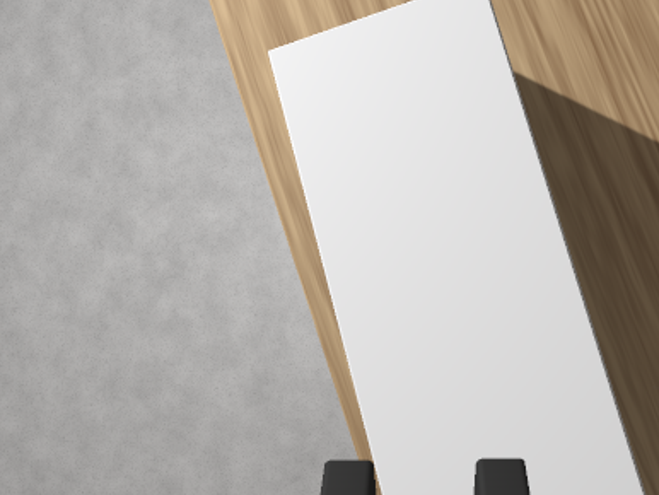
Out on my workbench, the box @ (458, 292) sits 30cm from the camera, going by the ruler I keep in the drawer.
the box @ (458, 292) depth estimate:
30cm
